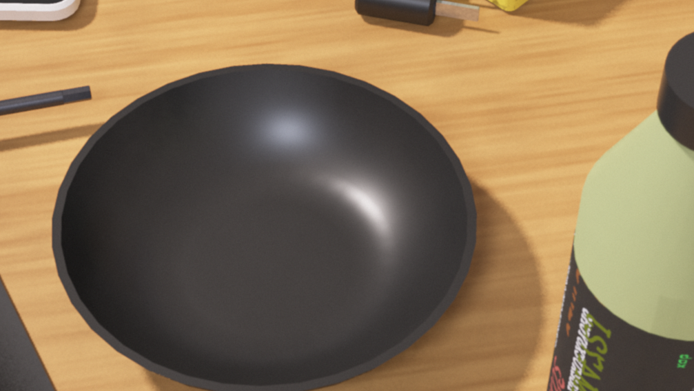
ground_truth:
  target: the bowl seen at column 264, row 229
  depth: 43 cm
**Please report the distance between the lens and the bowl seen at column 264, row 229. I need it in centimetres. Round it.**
43 cm

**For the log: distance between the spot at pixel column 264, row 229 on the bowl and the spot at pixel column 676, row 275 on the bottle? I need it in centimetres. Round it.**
15 cm

